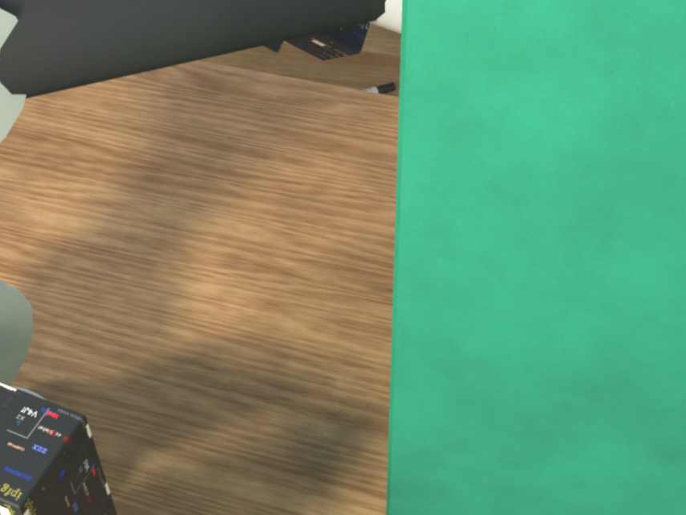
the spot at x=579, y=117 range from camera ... 38.6 cm
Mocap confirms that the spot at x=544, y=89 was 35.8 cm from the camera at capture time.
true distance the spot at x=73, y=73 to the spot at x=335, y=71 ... 151.7 cm
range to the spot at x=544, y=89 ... 35.8 cm
